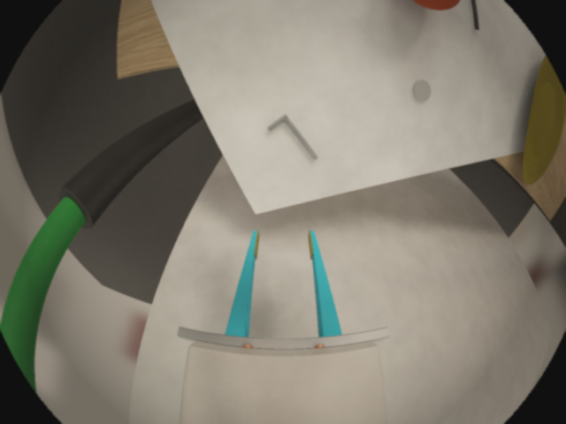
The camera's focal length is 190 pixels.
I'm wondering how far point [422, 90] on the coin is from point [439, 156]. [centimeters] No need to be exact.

Roughly 8 centimetres

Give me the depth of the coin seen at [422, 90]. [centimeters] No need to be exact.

Roughly 10 centimetres

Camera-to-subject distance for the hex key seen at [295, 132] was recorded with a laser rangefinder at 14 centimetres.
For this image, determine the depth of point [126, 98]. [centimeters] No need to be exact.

Roughly 77 centimetres

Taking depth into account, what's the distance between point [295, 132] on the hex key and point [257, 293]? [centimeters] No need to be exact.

Roughly 24 centimetres

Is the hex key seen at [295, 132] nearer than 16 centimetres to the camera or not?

Yes

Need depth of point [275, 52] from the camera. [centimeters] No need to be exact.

Roughly 10 centimetres

